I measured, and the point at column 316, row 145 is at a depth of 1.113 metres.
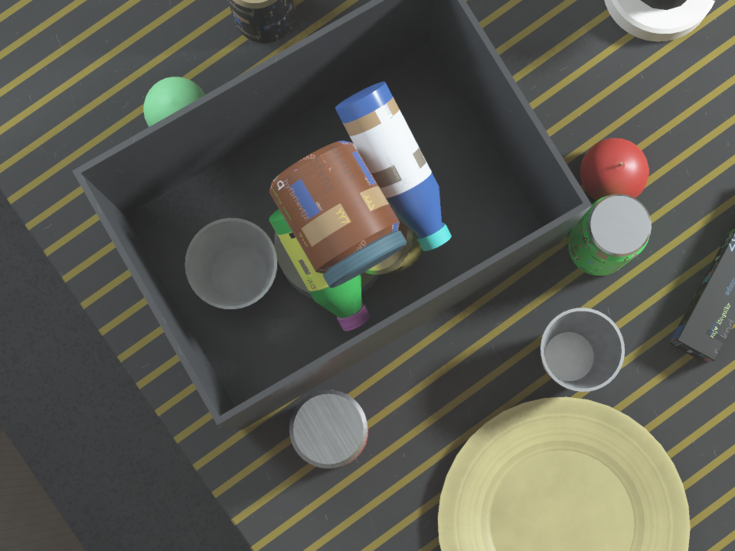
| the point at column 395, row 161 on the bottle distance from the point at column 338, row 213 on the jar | 0.064 metres. |
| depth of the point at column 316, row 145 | 1.113 metres. |
